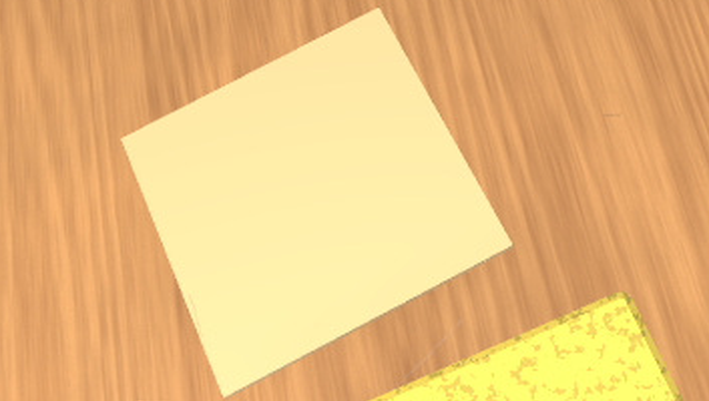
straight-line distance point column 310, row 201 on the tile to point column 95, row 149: 76 millimeters
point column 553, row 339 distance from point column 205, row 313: 105 millimeters
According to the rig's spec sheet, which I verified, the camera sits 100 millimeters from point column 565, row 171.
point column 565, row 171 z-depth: 100 millimeters
